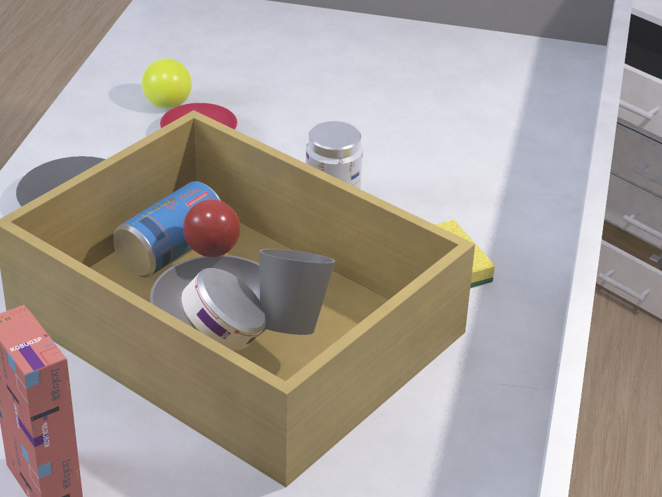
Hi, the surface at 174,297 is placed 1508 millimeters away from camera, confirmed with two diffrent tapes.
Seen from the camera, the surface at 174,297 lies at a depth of 1508 millimeters.
